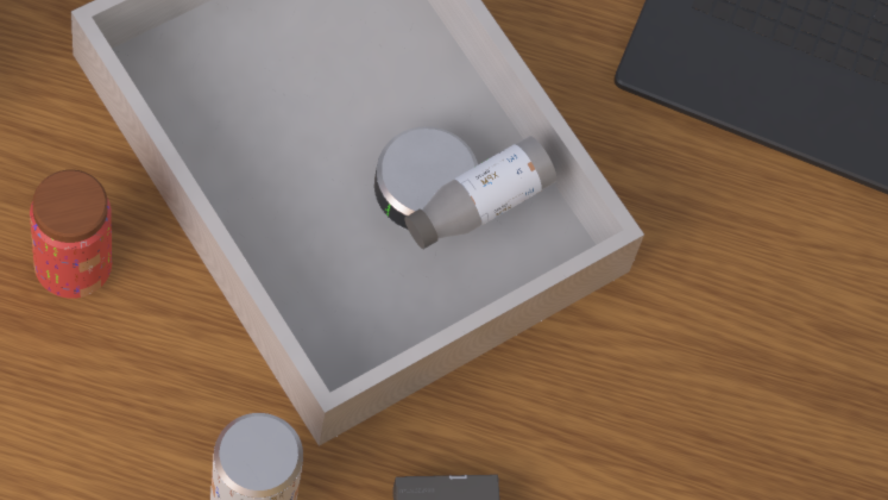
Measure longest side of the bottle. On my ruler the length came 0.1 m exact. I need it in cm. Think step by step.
True size = 10.0 cm, as given
There's nothing to calculate: the length is 10.0 cm.
